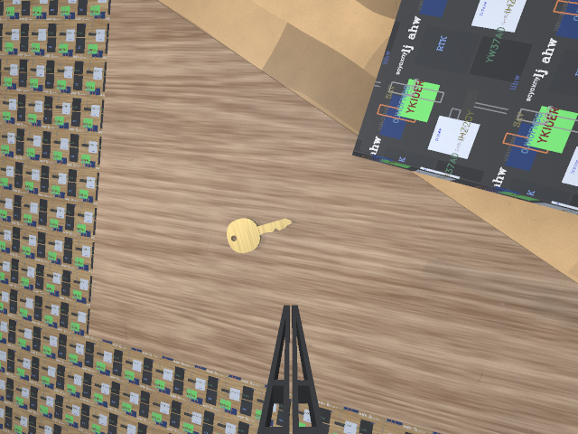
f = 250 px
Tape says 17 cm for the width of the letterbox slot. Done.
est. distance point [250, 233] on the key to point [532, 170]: 15 cm
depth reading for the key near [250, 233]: 16 cm
